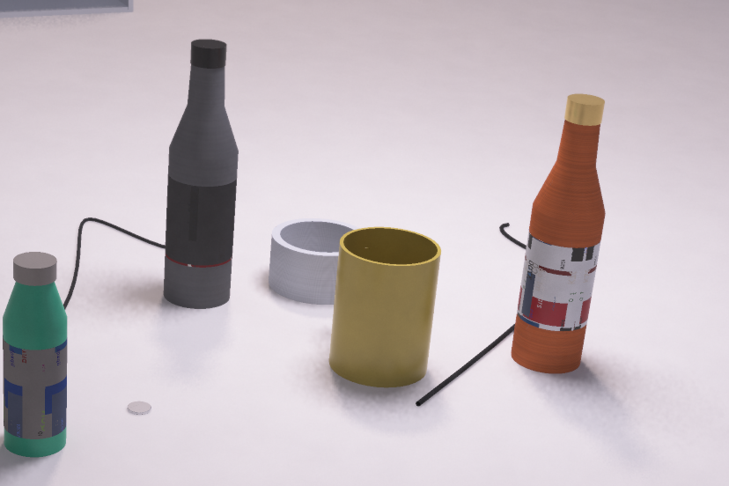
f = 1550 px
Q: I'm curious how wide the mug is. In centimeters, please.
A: Width-wise, the mug comes in at 8.1 centimeters.
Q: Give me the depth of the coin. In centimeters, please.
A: Along the camera's viewing axis, the coin is 119.8 centimeters out.
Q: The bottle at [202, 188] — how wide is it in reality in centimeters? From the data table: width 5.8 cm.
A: The width across the bottle at [202, 188] works out to 5.8 centimeters.
